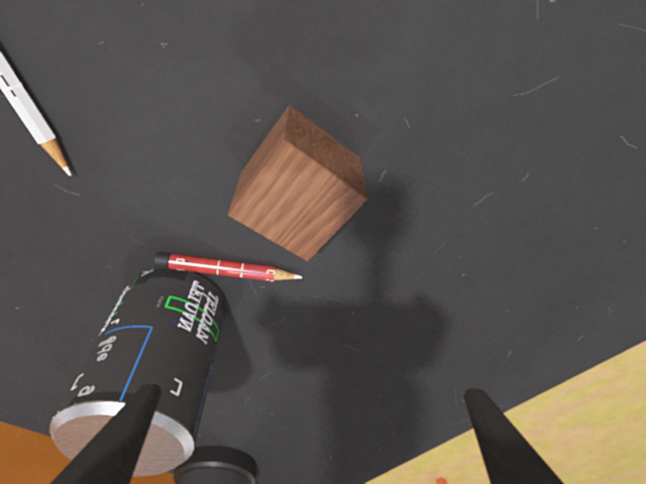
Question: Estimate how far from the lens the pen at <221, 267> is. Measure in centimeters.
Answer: 26.9

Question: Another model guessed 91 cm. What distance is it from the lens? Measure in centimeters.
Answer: 26.9

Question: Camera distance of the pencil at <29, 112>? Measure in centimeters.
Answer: 20.5

